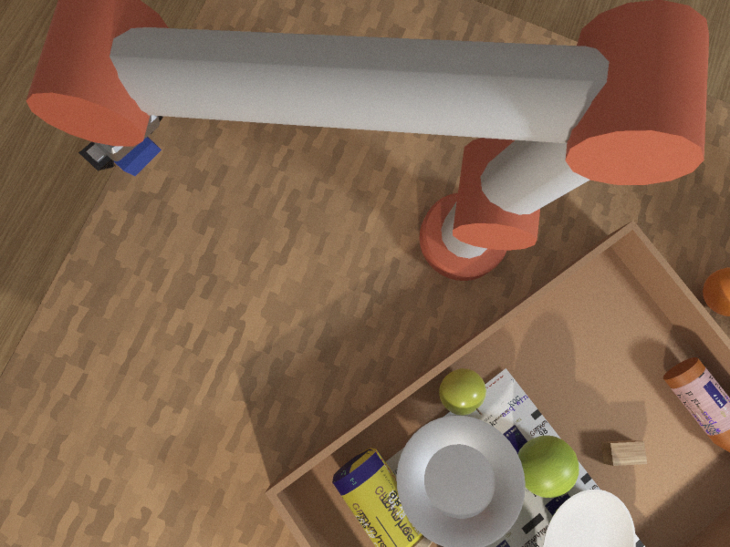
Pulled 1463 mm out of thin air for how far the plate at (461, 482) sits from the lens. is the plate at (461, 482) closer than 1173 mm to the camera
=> yes
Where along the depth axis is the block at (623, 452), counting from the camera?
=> It's 802 mm away.
